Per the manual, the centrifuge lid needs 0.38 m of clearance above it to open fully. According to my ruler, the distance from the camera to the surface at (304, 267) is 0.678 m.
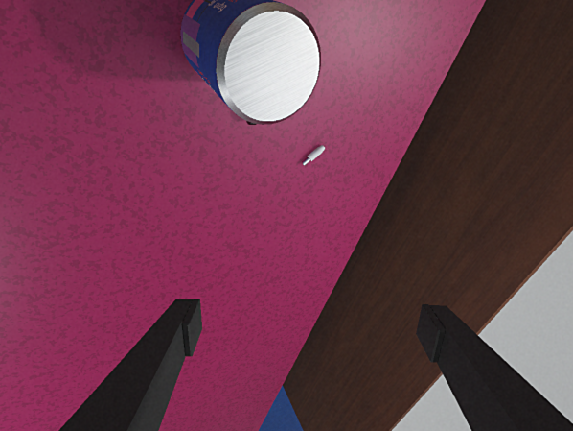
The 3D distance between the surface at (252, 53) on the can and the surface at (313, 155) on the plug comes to 0.265 m.
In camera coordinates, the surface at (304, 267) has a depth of 0.678 m.
